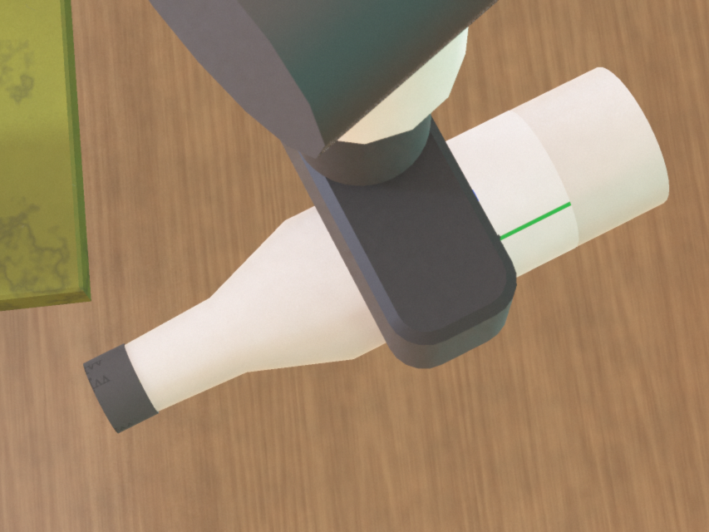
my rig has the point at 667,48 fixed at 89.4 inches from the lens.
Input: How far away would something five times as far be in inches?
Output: 447 inches.
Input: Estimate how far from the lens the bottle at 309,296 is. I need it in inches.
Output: 27.9 inches.
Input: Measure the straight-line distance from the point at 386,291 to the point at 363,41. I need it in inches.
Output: 7.4 inches.
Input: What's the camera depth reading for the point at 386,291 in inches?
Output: 21.1 inches.
